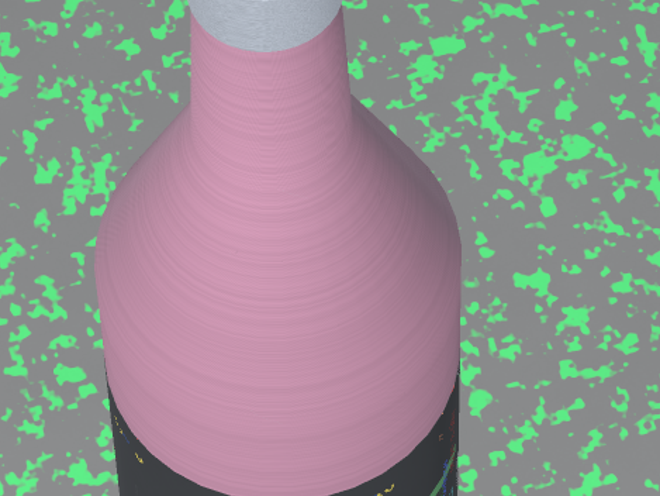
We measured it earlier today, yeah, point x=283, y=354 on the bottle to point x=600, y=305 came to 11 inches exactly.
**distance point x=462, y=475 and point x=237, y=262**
approximately 10 inches

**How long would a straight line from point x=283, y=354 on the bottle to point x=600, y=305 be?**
11 inches

